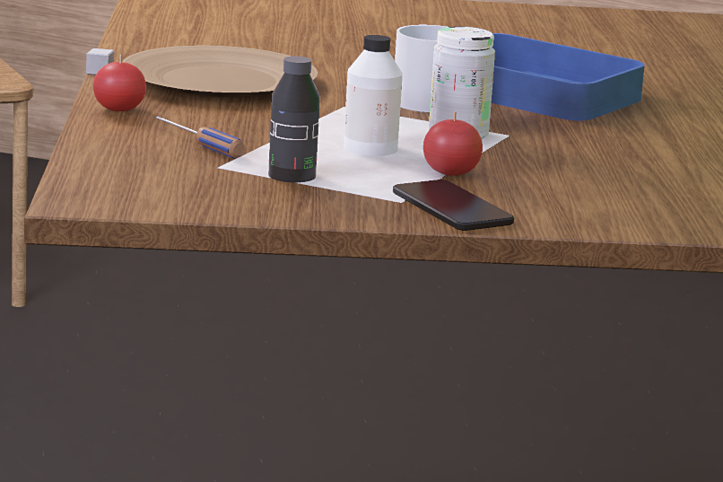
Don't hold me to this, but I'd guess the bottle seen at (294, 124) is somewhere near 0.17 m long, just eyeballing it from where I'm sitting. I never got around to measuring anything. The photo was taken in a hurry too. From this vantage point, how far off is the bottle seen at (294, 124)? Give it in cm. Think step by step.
Physical size ≈ 13.5 cm
Endpoints: (292, 182), (297, 56)
Apparent size = sqrt((297 - 292)^2 + (182 - 56)^2) = 126 px
Focal length ≈ 1990 px
Distance = focal length * physical size / apparent size = 1990 * 13.5 / 126 = 213.2 cm
